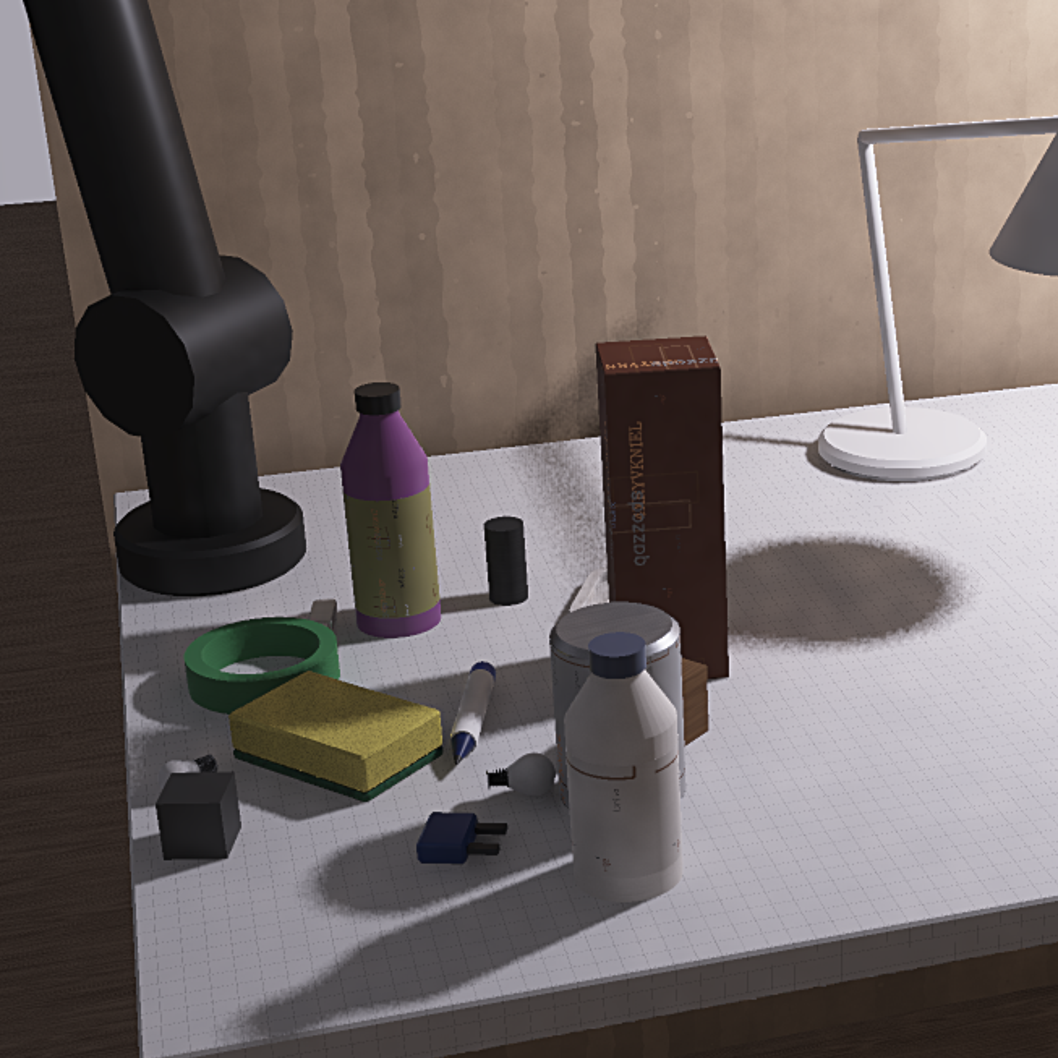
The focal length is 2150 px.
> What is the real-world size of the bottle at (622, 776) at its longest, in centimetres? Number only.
14.7
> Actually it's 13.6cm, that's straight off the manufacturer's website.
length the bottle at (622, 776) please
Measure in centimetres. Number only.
13.6
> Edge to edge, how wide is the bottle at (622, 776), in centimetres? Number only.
5.4
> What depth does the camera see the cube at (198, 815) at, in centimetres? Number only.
110.3
